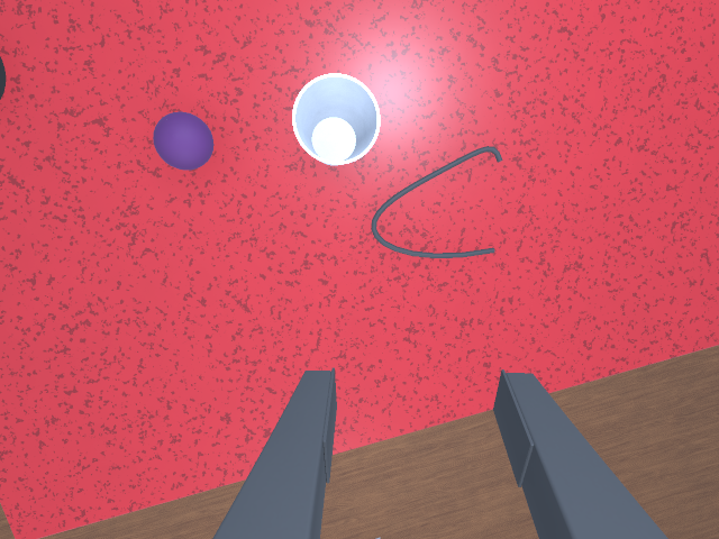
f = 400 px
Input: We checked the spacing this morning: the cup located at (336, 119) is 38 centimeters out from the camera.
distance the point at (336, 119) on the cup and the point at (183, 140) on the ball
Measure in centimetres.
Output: 13.7 centimeters.
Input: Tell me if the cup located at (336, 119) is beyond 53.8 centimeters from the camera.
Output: No.
